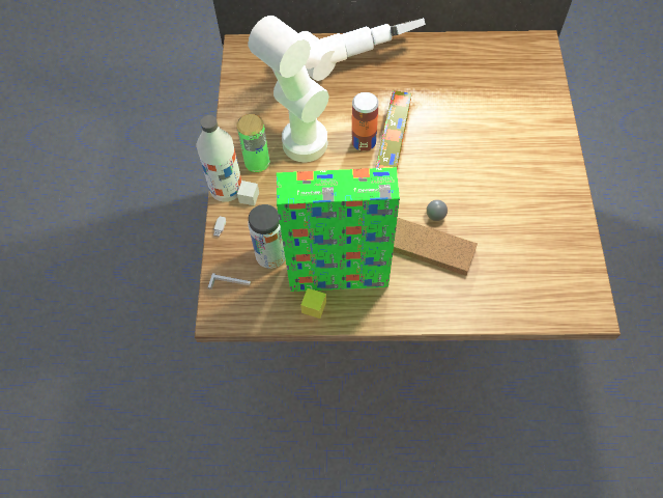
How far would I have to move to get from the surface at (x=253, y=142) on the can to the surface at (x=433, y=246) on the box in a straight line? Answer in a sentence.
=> A straight line from the surface at (x=253, y=142) on the can to the surface at (x=433, y=246) on the box would be 0.41 meters long.
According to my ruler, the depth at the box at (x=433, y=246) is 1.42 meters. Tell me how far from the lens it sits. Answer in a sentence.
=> Along the camera's viewing axis, the box at (x=433, y=246) is 1.42 meters out.
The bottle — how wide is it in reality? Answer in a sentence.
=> The width across the bottle works out to 0.07 meters.
